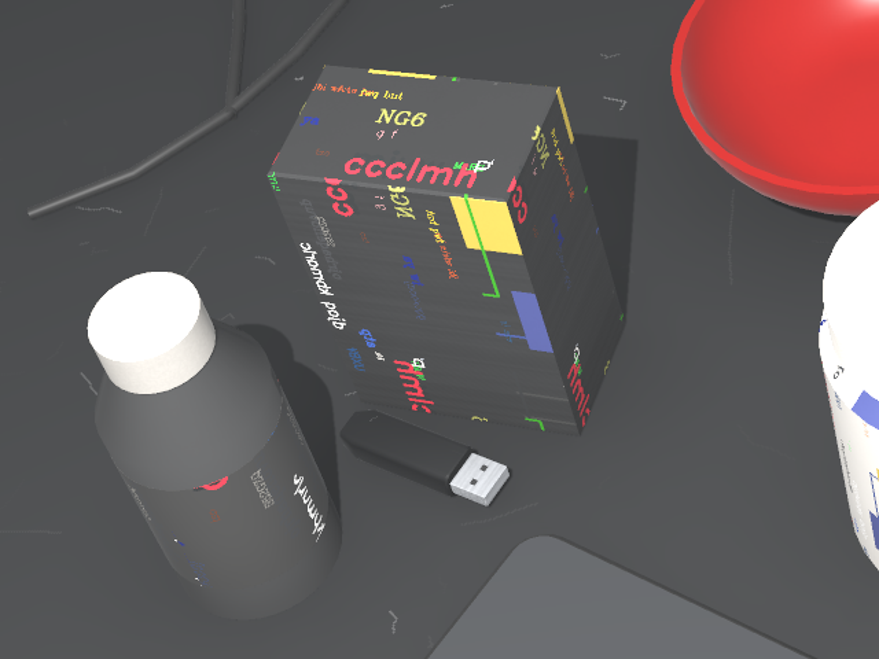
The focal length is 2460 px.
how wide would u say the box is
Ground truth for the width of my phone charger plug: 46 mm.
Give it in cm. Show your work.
Distance from the camera ≈ 68.5 cm
Edges: (291, 234), (607, 265)
Apparent span = √((607 − 291)² + (265 − 234)²) = 318 px
True span = distance from the camera × apparent span / focal length = 68.5 × 318 / 2460 = 8.9 cm
